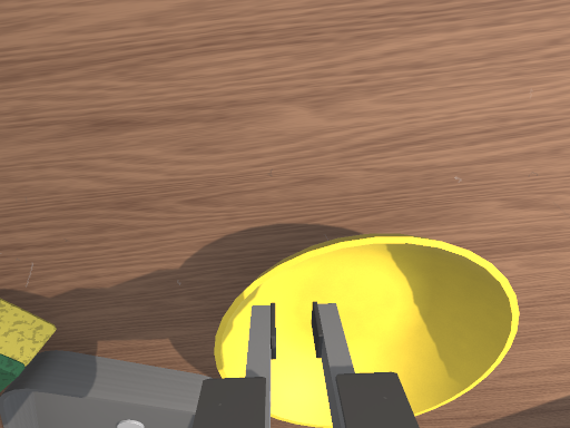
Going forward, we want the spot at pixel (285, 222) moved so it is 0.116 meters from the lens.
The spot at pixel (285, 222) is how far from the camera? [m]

About 0.139 meters

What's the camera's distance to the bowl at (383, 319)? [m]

About 0.172 meters

